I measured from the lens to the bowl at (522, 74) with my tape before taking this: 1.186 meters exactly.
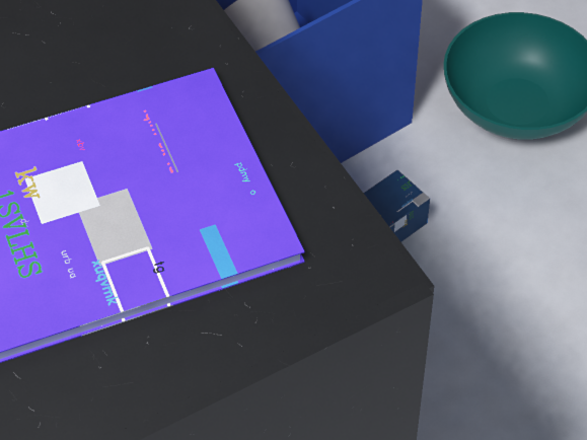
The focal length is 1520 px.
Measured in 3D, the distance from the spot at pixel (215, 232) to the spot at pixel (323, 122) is 0.476 meters.
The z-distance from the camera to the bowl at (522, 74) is 1.186 meters.
